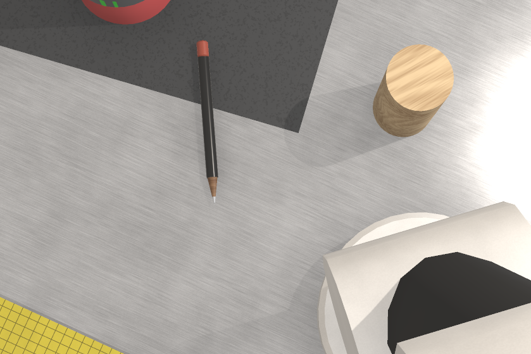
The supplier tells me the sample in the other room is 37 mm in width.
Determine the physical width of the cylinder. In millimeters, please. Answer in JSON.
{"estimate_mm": 40}

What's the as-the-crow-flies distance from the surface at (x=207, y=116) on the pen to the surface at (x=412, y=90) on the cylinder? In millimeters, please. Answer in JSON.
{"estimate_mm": 157}

